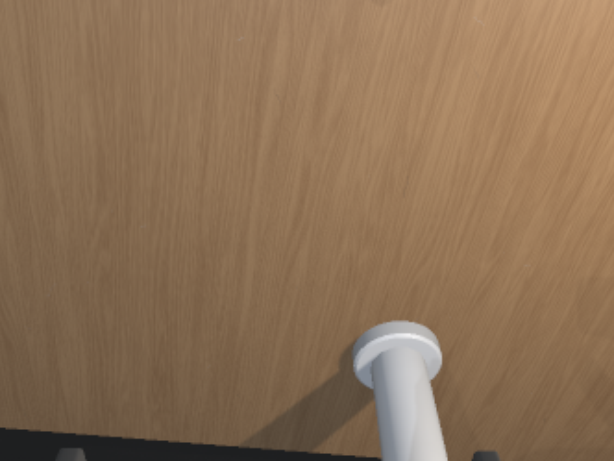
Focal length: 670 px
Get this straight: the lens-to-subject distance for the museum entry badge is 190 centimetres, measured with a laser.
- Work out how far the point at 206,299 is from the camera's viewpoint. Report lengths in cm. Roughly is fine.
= 64
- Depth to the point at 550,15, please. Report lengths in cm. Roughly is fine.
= 49
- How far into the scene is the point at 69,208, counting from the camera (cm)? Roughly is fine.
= 57
